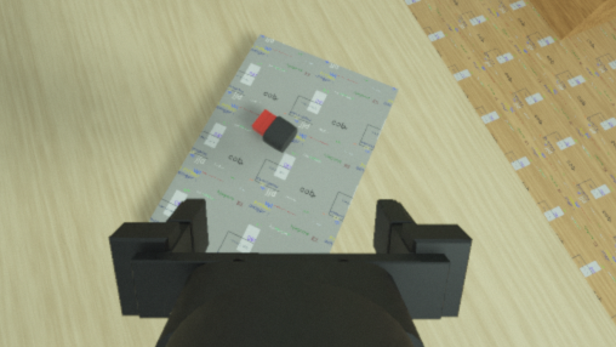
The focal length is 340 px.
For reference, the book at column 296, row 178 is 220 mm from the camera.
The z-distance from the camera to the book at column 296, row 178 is 220 mm.
